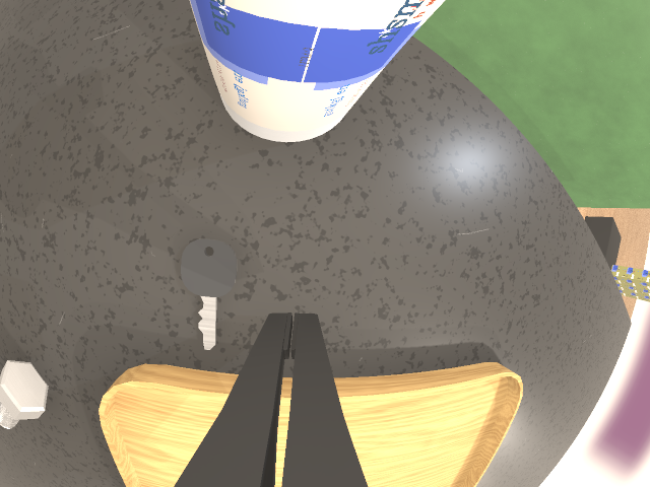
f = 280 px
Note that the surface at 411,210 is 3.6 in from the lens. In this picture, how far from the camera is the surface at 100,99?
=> 2.6 in
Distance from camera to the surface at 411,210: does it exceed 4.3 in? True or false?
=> false
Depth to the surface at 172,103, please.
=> 2.8 in
